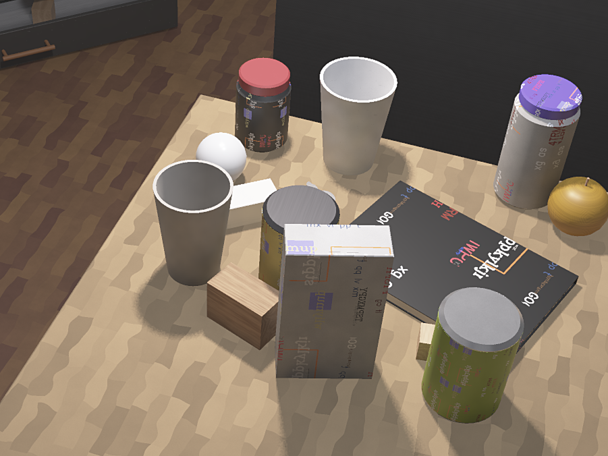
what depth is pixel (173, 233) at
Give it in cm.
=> approx. 100.6cm
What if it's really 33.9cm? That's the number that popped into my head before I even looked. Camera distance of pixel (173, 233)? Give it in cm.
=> approx. 100.6cm
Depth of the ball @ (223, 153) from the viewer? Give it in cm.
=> approx. 113.9cm
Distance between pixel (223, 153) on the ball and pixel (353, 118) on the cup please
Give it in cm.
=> approx. 14.6cm
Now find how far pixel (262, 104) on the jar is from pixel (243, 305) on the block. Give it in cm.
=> approx. 28.1cm
